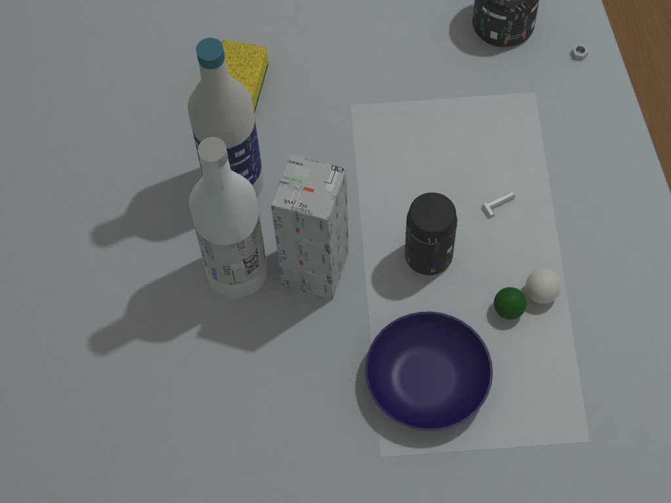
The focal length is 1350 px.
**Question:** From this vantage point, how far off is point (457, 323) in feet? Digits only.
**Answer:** 5.3

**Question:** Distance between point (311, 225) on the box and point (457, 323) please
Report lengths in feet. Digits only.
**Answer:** 0.8

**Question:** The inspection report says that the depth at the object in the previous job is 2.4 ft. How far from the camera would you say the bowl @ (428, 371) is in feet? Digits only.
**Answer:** 5.3

